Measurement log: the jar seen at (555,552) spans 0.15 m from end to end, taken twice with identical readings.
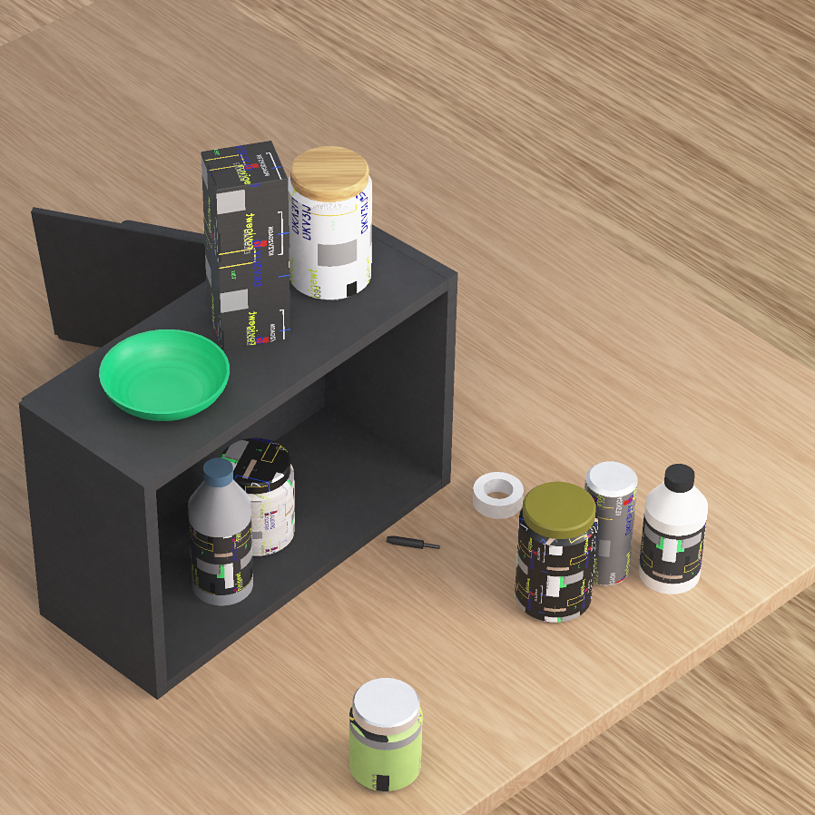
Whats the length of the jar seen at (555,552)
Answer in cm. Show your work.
Actual size ≈ 15.0 cm (your figure)
There's nothing to calculate: the length is 15.0 cm.
